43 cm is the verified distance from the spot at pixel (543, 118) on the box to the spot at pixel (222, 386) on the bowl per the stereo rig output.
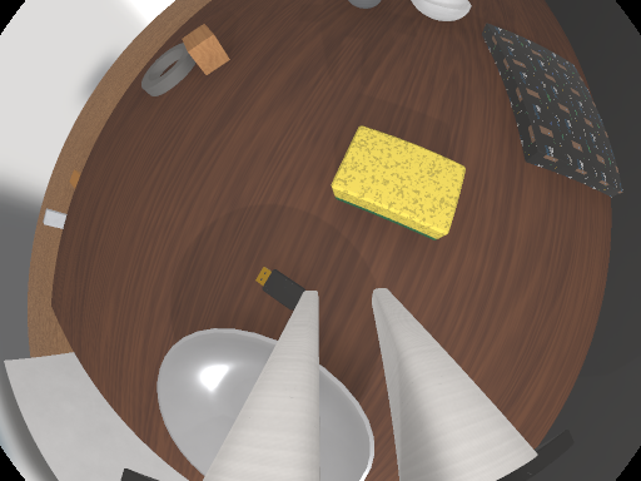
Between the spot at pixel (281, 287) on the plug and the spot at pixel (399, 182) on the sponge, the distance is 12 cm.
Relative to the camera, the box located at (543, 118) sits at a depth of 15 cm.
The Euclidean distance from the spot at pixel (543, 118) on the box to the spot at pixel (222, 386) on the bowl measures 43 cm.
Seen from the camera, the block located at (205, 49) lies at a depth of 22 cm.
